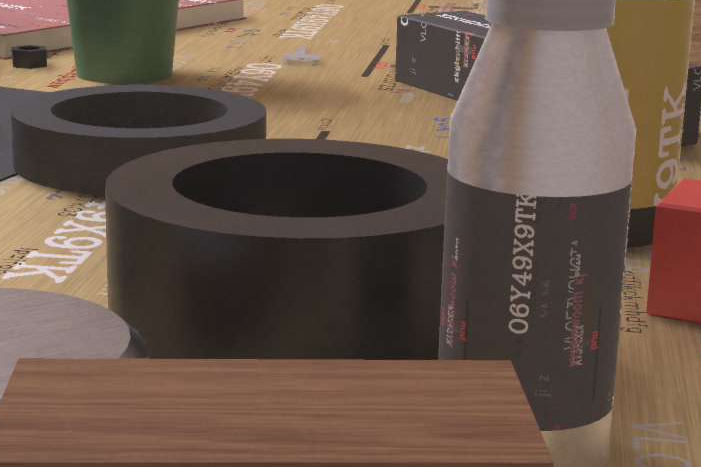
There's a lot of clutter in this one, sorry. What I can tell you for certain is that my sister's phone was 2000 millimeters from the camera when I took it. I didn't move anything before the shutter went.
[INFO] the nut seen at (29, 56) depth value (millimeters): 868
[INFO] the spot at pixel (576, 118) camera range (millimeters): 343
